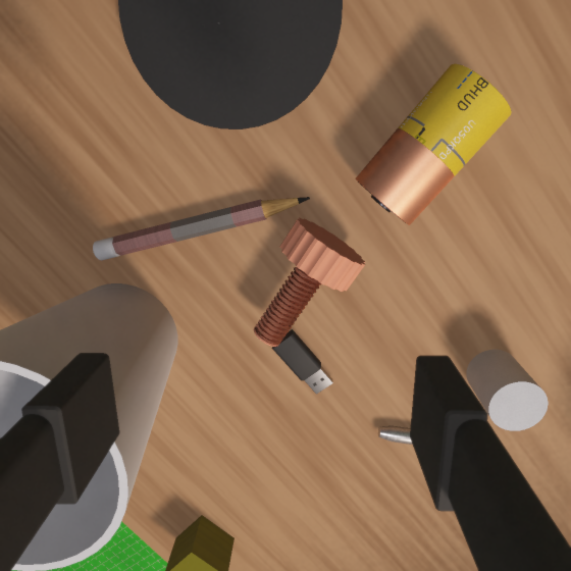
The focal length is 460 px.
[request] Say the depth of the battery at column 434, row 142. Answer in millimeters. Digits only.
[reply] 186
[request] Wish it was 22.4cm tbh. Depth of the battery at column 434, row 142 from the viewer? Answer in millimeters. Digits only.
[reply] 186
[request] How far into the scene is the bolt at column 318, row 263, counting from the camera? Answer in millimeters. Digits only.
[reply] 200
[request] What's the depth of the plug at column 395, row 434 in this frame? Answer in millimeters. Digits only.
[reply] 261
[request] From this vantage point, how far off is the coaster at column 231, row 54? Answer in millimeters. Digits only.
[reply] 205
